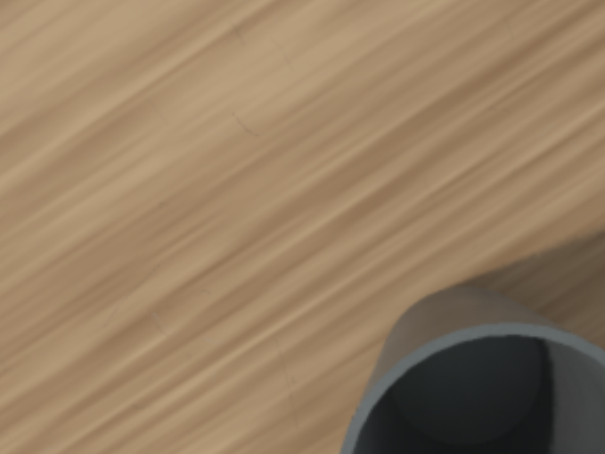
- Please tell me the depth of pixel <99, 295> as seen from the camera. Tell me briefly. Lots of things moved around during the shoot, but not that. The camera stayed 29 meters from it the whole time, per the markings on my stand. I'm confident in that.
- 29 meters can't be right. It looks like about 0.372 meters.
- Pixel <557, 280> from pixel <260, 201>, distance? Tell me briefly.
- Somewhere around 0.106 meters.
